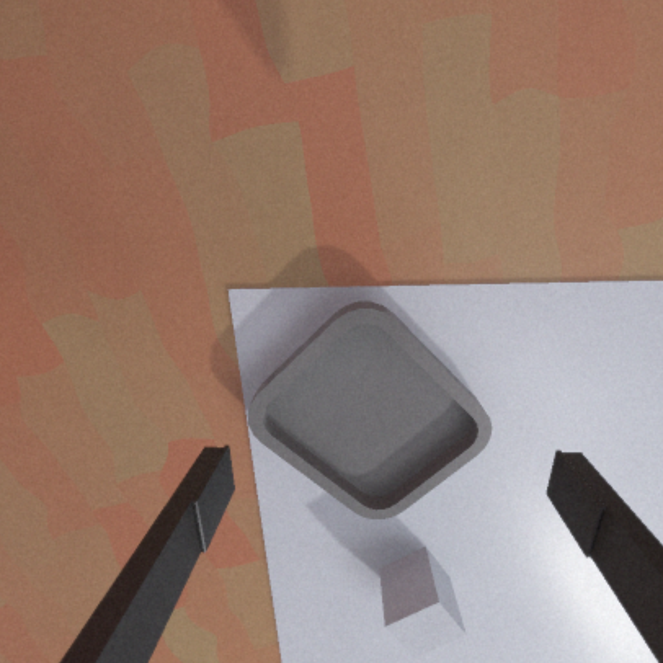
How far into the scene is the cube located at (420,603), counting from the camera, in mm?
196 millimetres

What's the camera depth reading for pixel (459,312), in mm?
172 millimetres

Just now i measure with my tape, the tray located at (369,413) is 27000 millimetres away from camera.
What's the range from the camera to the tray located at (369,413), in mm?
I think there's been a mix-up: it looks like 189 millimetres, not 27000 millimetres.

